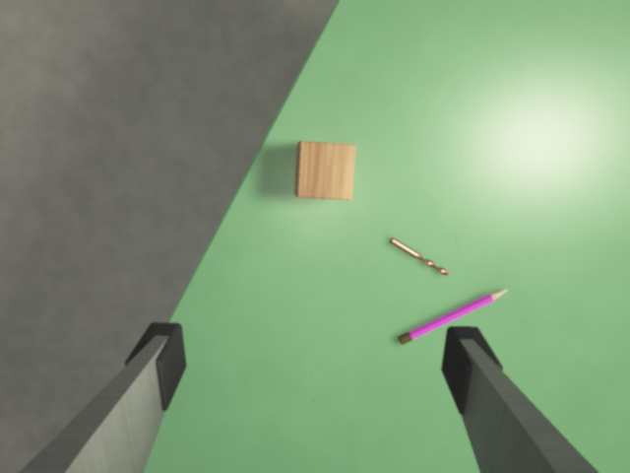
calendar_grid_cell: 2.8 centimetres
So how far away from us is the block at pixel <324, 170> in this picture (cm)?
Close to 33.4 centimetres.
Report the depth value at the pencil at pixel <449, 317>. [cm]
I'd estimate 40.3 centimetres.
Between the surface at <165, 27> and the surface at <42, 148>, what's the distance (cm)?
Estimated: 47 centimetres.
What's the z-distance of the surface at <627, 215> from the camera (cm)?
I'd estimate 41.2 centimetres.
